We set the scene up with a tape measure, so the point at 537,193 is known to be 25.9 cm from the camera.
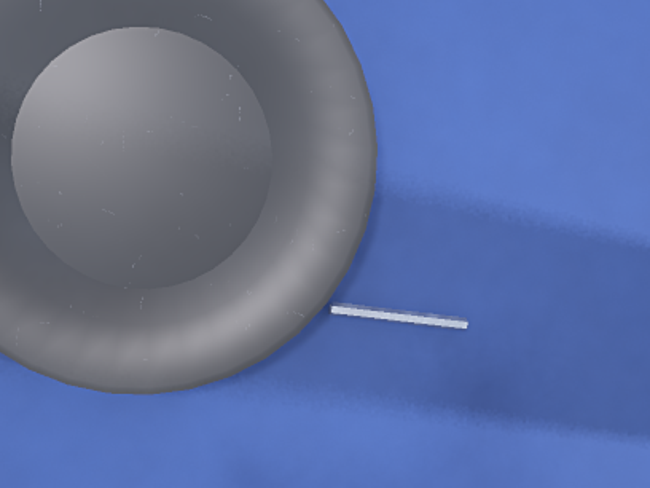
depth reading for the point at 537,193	25.9 cm
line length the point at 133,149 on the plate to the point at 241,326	8.5 cm
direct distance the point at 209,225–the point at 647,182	18.8 cm
